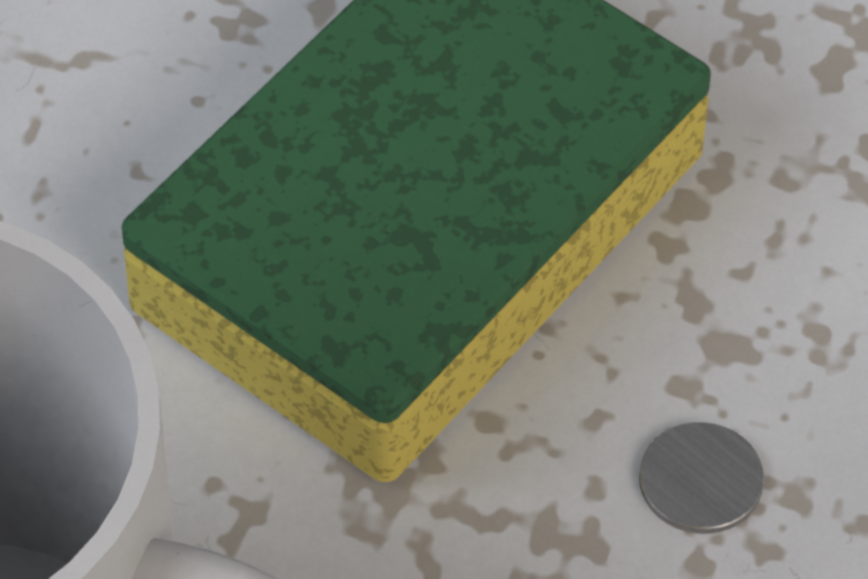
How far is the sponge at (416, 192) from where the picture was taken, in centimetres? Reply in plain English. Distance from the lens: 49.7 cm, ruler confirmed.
You said it's 49.7cm.
